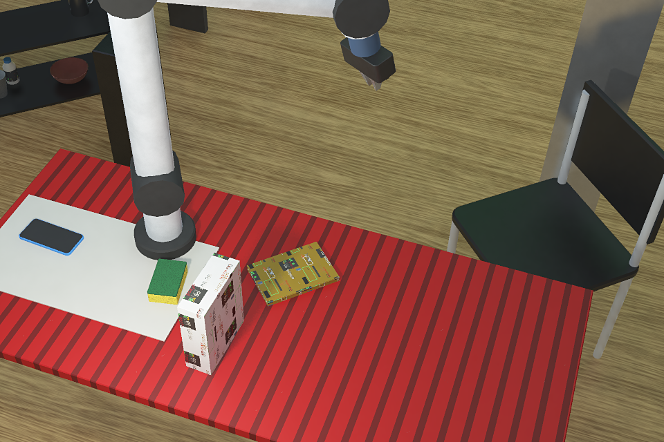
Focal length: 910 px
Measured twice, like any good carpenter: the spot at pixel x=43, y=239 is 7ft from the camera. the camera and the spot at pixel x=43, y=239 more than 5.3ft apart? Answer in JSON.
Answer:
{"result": true}
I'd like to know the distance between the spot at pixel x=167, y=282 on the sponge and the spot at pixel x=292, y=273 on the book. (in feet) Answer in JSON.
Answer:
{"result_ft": 0.9}
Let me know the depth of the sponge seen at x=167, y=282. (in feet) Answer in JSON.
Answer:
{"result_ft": 6.6}
